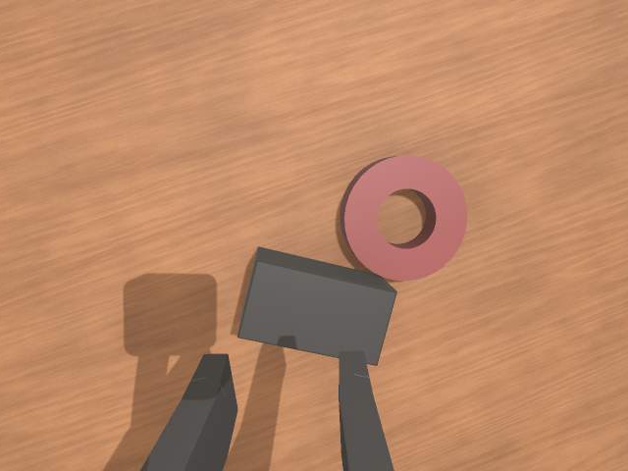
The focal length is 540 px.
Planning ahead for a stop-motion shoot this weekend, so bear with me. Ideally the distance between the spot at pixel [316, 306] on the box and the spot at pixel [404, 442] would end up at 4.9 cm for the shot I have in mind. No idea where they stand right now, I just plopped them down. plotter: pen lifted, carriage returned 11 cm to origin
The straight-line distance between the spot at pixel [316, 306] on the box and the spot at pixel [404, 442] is 12 cm.
